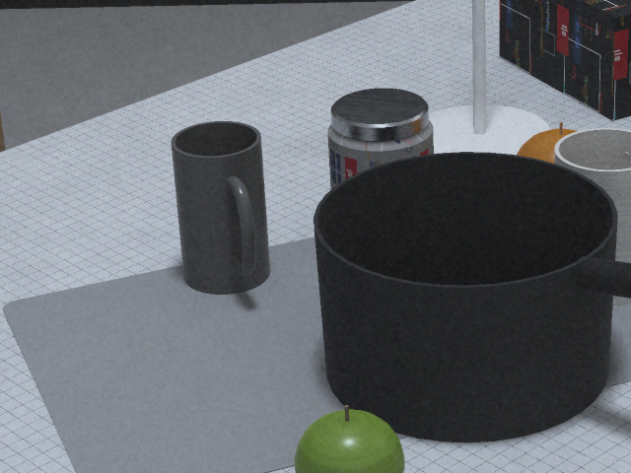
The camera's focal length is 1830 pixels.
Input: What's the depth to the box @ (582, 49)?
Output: Approximately 162.8cm
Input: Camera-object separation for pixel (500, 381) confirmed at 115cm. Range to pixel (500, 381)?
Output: 115cm
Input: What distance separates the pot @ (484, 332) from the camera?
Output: Approximately 113.2cm
